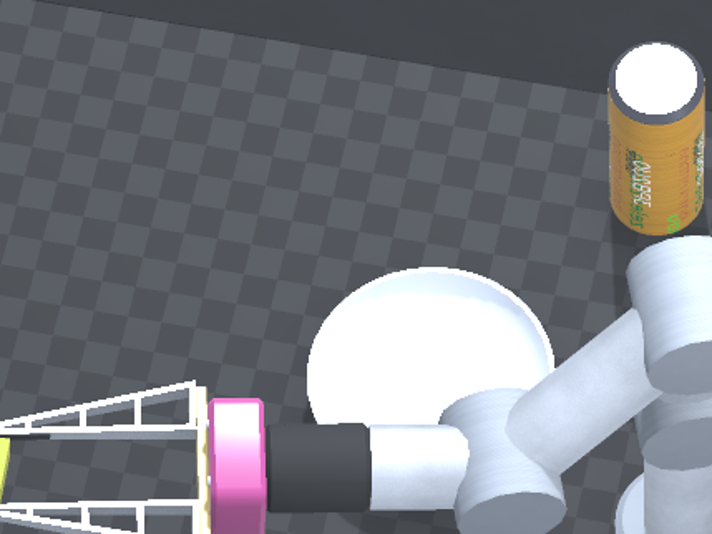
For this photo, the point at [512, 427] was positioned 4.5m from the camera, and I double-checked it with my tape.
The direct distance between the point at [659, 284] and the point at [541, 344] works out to 0.3m.
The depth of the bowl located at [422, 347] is 4.8m.
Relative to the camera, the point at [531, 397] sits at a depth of 4.5m.
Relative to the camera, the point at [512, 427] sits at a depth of 4.5m.
